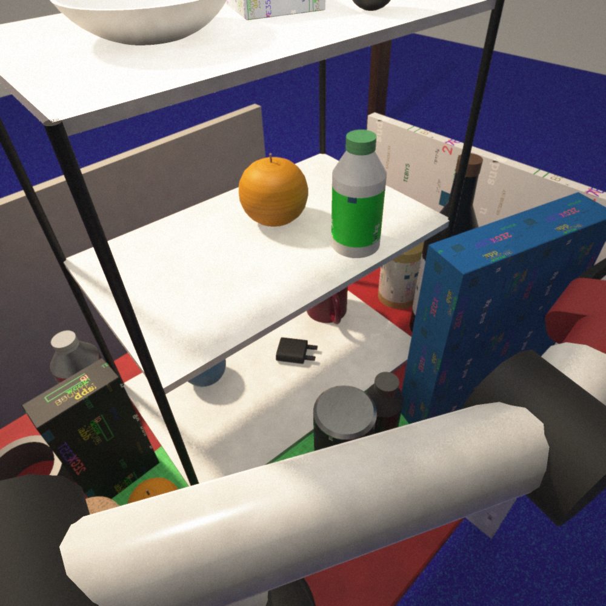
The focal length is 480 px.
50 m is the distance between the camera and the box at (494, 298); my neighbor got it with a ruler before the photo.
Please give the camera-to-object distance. About 50.3 cm, going by the photo. Is 50 m a typo?
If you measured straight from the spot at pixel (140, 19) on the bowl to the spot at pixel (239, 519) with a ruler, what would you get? 31.5 cm
